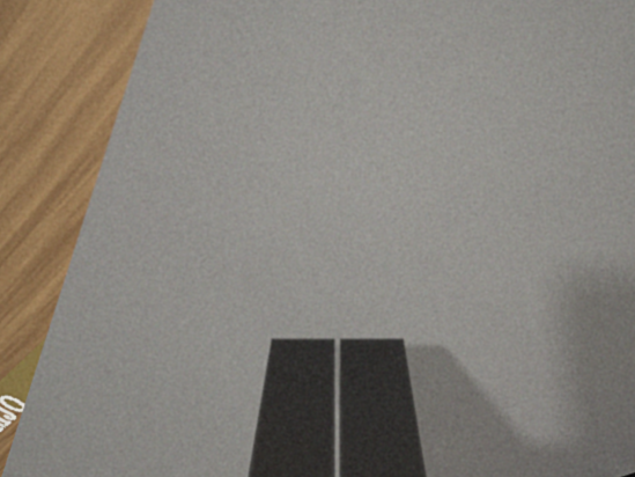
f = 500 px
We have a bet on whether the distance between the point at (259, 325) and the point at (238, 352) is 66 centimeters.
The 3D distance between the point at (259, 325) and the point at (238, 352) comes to 1 centimeter.
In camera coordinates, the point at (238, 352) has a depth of 11.9 centimeters.
